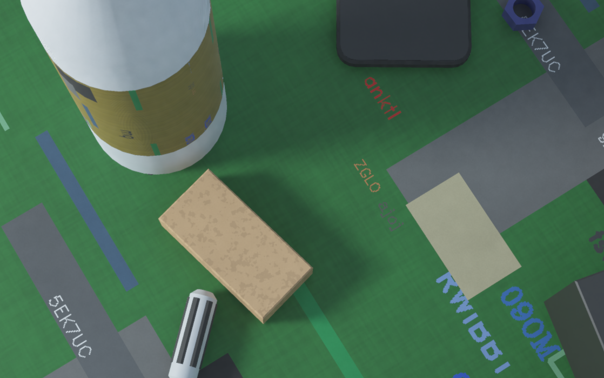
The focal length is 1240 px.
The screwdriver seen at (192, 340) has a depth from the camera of 64 cm.
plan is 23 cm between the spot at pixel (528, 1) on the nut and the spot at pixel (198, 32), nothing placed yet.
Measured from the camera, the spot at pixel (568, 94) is 69 cm away.
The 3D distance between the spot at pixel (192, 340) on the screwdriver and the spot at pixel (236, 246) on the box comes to 5 cm.
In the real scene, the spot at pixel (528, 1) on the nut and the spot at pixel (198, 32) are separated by 25 cm, point to point.
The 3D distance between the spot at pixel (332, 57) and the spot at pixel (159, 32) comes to 22 cm.
